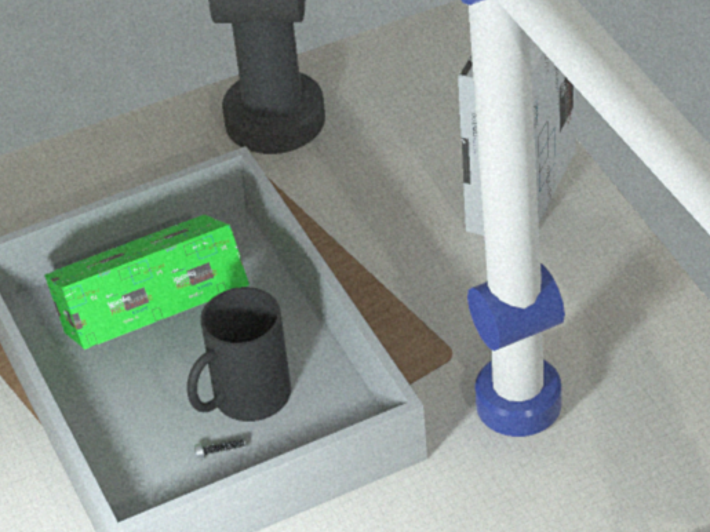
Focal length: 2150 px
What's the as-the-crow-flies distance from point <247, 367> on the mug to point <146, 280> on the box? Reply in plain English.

From point <247, 367> on the mug to point <146, 280> on the box it is 0.15 m.

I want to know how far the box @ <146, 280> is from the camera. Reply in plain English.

The depth of the box @ <146, 280> is 2.05 m.

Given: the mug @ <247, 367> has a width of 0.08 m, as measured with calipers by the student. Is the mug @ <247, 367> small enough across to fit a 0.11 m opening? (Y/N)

Y

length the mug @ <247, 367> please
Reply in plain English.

The true length of the mug @ <247, 367>, not its pixel size, is 0.13 m.

